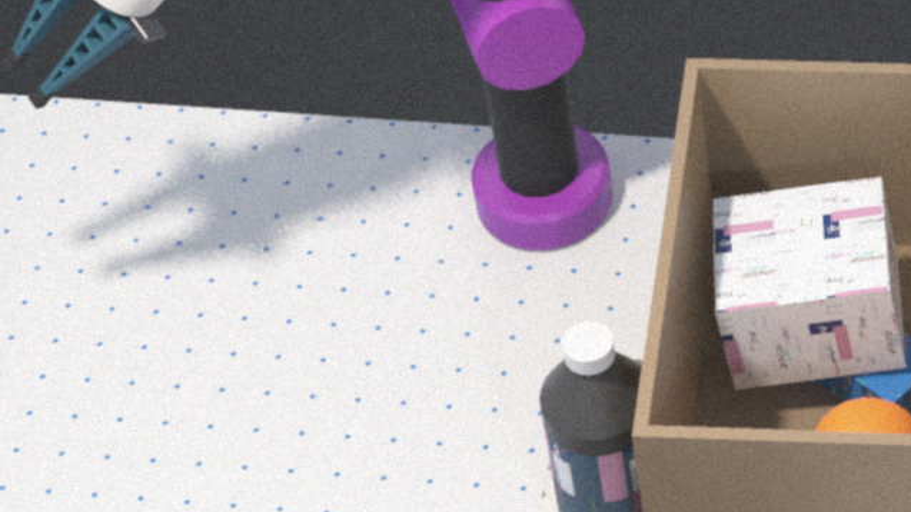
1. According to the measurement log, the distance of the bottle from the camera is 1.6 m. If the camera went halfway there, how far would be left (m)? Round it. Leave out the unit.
0.8
